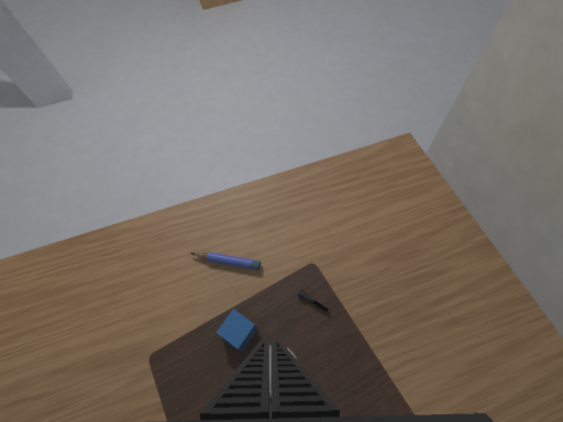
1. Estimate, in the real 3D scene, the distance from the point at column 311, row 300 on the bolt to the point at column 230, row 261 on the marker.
About 15.3 cm
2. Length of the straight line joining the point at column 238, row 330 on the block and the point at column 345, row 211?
About 28.6 cm
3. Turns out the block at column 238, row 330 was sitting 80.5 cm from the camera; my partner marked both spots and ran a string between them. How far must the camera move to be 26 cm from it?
54.5 cm
